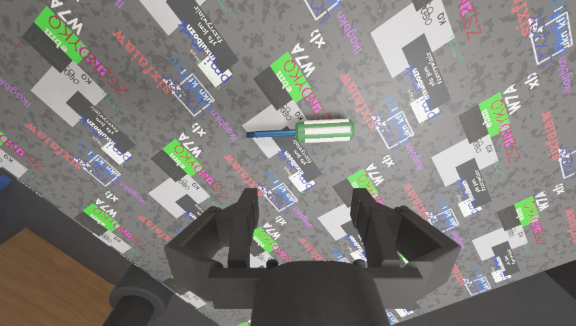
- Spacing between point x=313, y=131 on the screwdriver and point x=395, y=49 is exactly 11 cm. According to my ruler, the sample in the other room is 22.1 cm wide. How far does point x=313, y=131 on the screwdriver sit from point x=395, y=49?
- 11 cm
